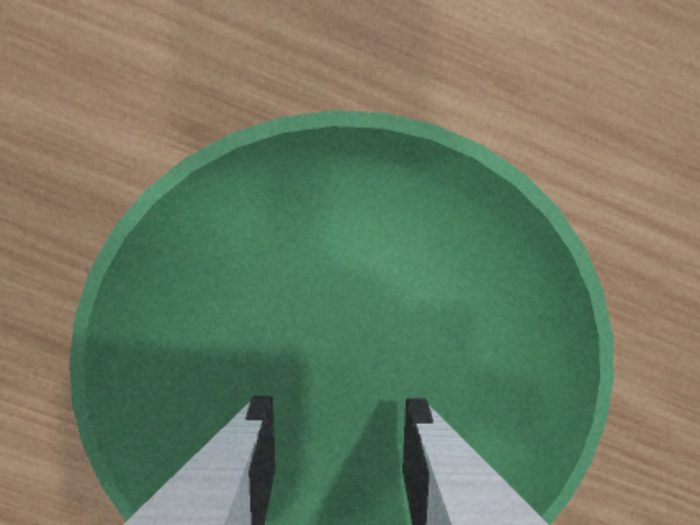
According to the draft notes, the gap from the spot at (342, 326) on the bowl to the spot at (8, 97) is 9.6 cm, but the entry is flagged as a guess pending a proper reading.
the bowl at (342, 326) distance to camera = 12.1 cm
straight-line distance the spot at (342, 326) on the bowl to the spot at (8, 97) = 10.1 cm
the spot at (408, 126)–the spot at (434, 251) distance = 3.7 cm
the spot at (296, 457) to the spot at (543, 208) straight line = 9 cm
